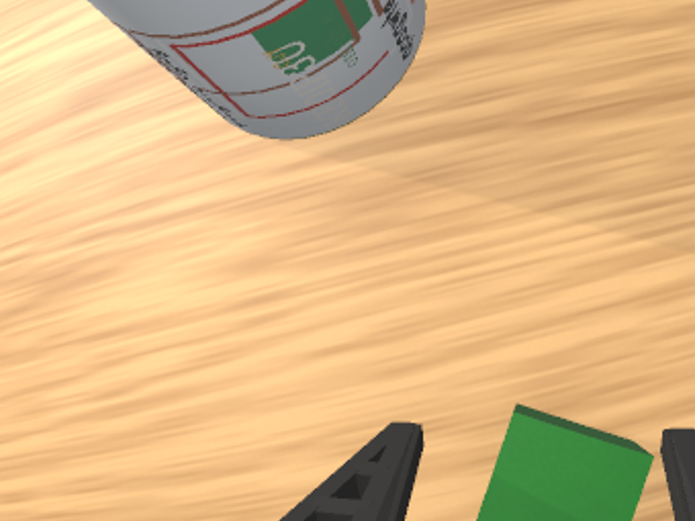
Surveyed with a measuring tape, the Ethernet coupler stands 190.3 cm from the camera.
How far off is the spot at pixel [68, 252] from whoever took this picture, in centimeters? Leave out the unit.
15.6
